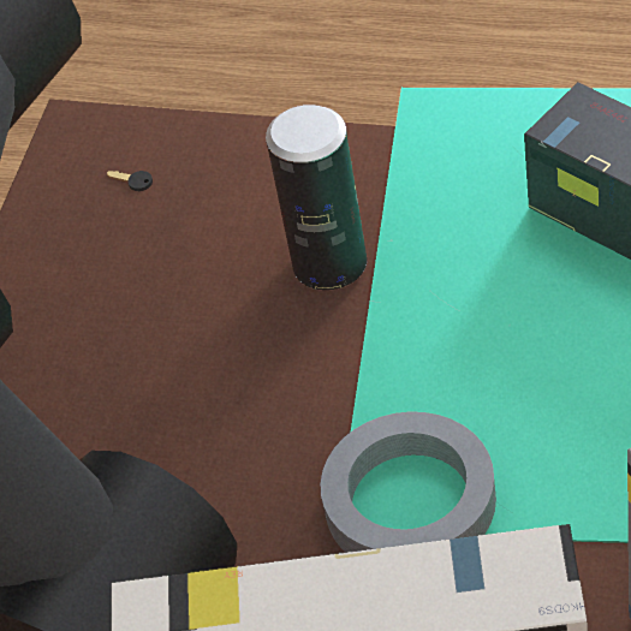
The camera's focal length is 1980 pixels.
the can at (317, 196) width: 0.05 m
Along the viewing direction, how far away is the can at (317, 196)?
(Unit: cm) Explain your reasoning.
True size = 5.0 cm (your figure)
Edge pixels: (280, 205), (355, 190)
Size in the image = √((355 − 280)² + (205 − 190)²) = 76 px
Distance = focal length × true size / size in the image = 1980 × 5.0 / 76 = 130.3 cm
